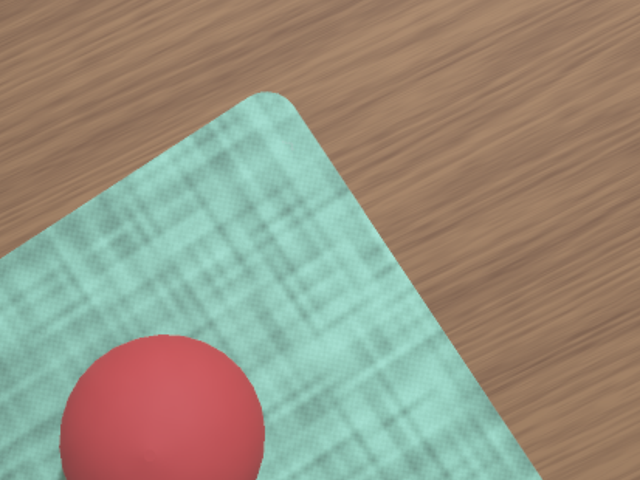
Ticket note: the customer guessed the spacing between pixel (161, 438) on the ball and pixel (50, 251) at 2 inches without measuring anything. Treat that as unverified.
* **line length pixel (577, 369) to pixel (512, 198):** 2.7 inches.
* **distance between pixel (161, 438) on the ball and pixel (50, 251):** 4 inches.
